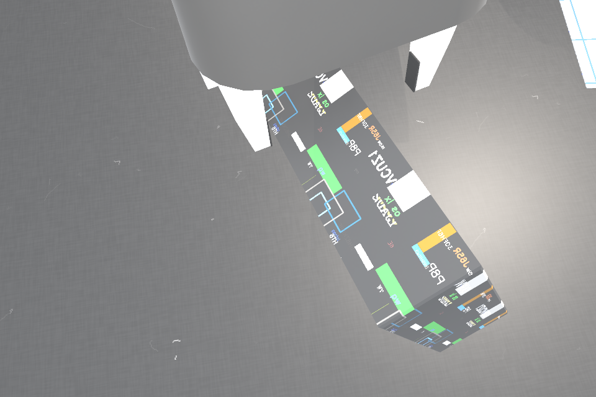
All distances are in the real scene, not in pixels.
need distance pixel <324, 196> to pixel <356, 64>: approx. 0.313 m
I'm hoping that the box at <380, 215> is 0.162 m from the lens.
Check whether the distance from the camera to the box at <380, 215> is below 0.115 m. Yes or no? no
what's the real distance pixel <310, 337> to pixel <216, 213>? approx. 0.125 m
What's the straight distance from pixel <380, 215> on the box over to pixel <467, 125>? approx. 0.305 m
